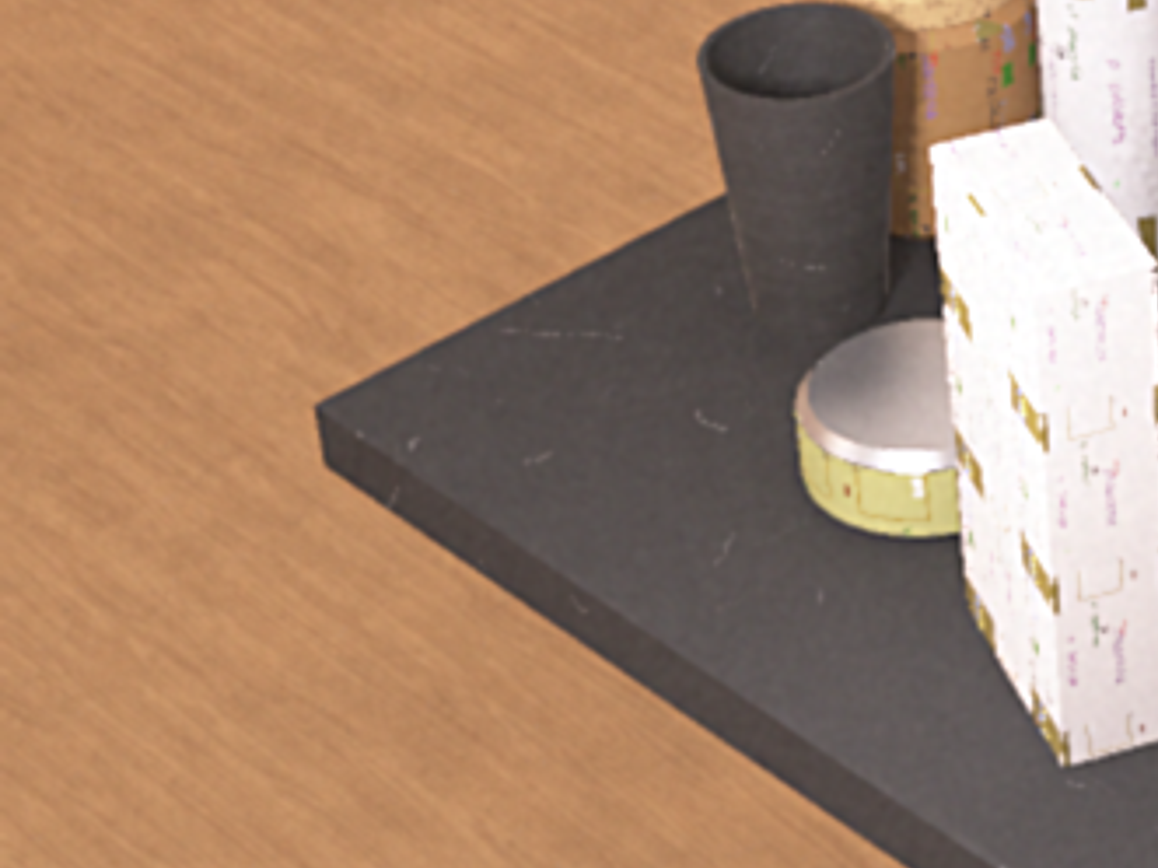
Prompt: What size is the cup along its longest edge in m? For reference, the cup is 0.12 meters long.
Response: 0.12 meters

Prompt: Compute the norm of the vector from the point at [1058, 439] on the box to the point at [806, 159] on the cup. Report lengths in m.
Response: 0.26 meters

